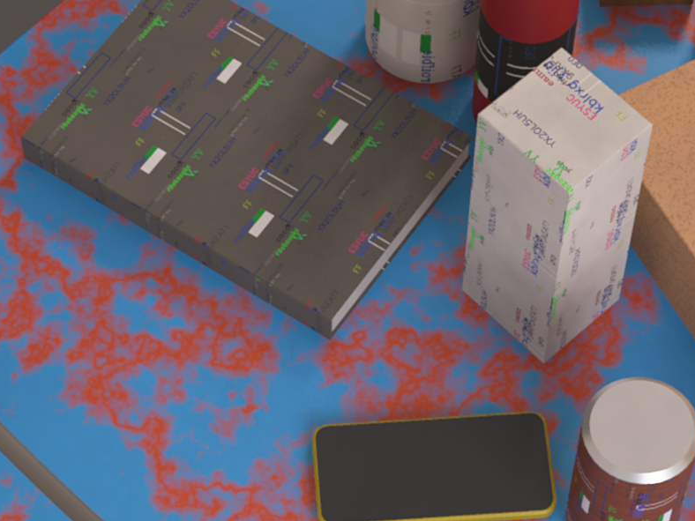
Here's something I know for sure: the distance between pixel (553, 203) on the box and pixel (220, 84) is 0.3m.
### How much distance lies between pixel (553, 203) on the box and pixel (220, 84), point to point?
0.3m

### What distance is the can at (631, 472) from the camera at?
1.4m

